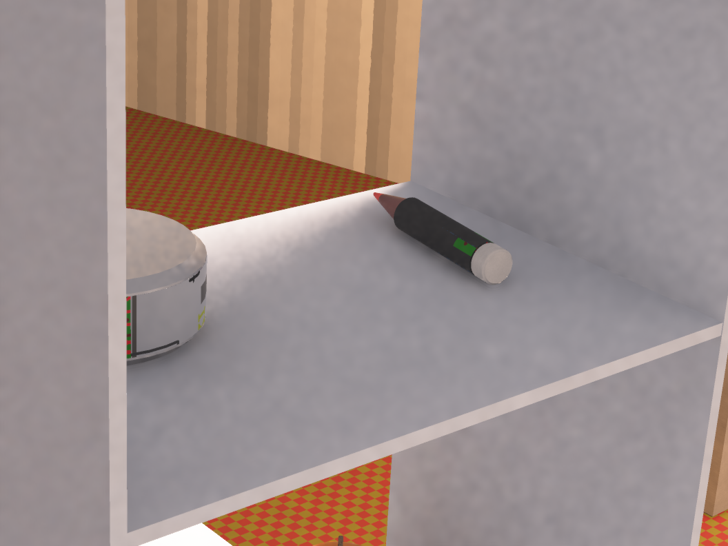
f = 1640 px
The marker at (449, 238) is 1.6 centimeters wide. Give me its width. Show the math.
Actual span = 1.6 cm (from the question)
Answer: 1.6 cm
